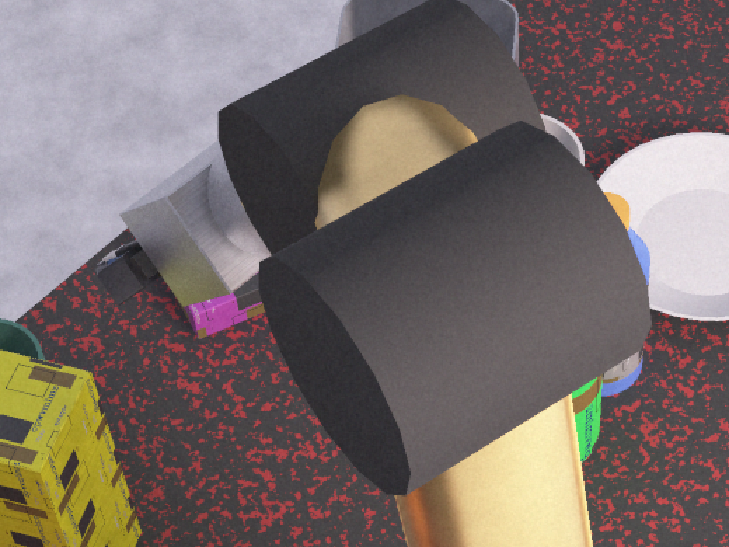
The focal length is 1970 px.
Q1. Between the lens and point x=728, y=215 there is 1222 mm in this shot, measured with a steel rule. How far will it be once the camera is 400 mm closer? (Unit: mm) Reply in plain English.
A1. It works out to 822 mm.

